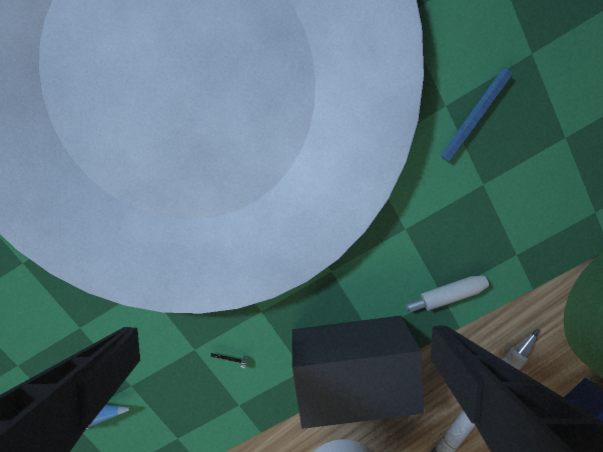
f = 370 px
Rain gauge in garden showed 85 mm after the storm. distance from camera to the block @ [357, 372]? 198 mm
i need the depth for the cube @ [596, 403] 235 mm
